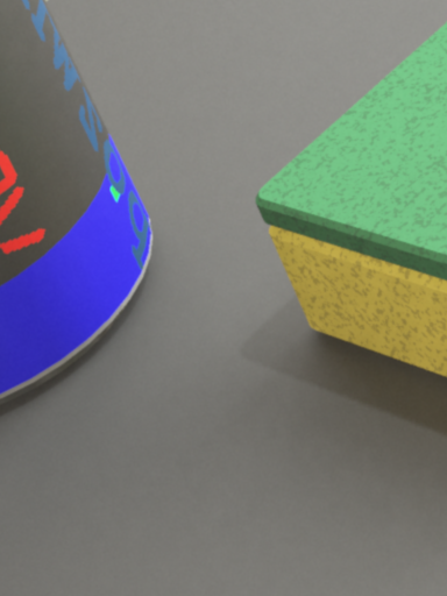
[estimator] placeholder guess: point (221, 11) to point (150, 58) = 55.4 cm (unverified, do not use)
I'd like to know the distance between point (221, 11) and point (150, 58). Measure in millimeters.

20 millimetres.

